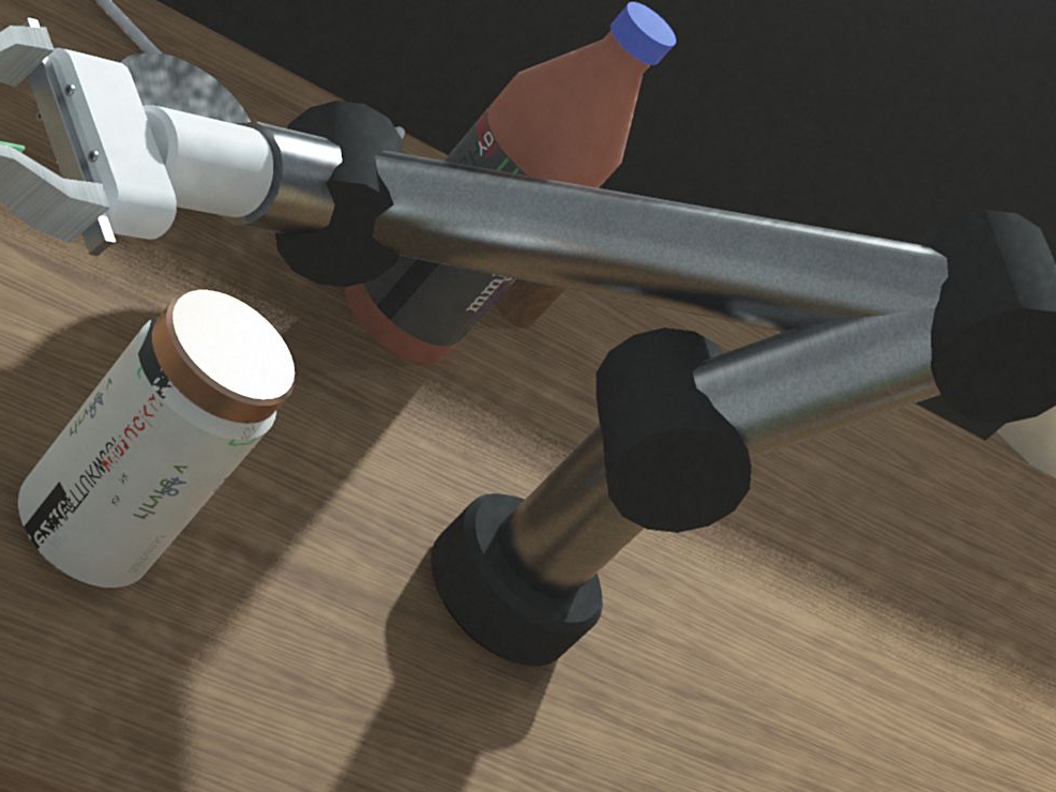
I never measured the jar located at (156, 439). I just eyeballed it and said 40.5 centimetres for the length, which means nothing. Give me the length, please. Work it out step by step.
Depth ≈ 84.2 cm
Edge pixels: (48, 561), (259, 315)
Size in pixels = √((259 - 48)² + (561 - 315)²) = 324 px
Focal length ≈ 2090 px
Real size = depth × size in pixels / focal length = 84.2 × 324 / 2090 = 13.1 cm
